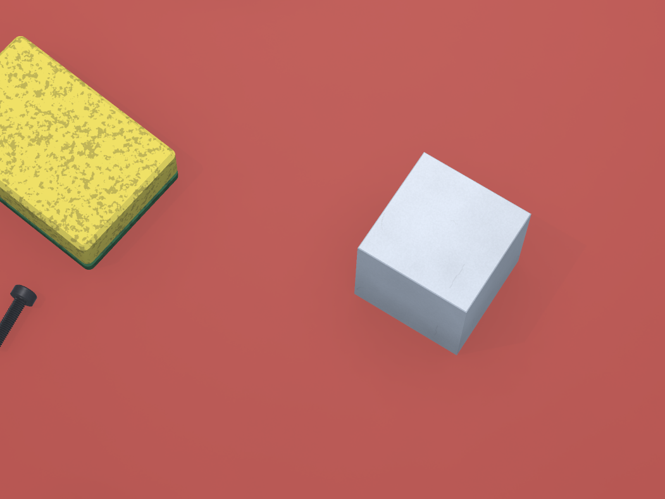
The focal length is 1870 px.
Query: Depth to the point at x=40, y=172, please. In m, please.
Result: 0.84 meters.
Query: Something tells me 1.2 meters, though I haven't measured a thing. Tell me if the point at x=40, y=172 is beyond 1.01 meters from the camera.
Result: No.
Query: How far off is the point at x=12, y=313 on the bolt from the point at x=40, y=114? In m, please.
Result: 0.09 meters.
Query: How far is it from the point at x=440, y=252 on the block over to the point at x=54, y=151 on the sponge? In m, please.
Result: 0.18 meters.
